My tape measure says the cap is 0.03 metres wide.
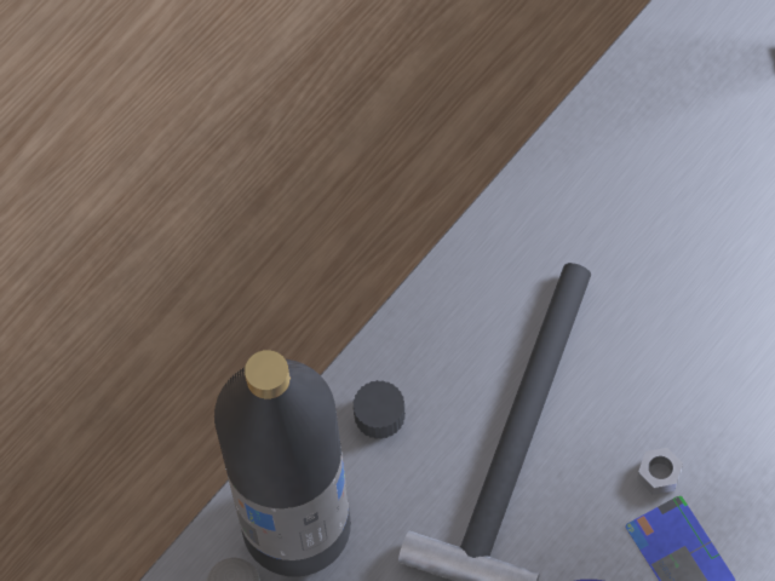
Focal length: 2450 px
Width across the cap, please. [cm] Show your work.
Physical size ≈ 3.0 cm (as stated)
No estimate is needed, so the answer is 3.0 cm.
